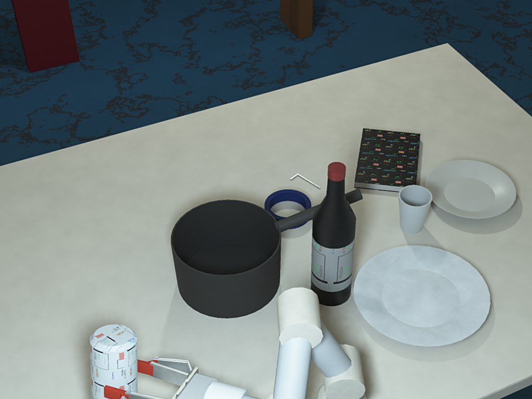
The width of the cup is 0.06 meters.
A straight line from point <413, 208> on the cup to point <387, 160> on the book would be 0.23 meters long.
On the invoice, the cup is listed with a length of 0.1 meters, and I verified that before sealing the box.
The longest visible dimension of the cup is 0.1 meters.
